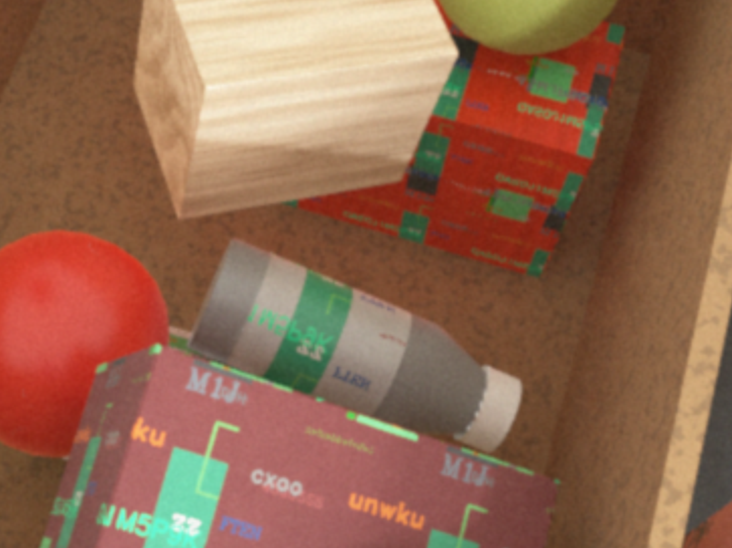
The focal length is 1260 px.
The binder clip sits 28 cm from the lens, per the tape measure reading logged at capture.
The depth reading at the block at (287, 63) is 39 cm.
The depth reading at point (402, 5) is 41 cm.
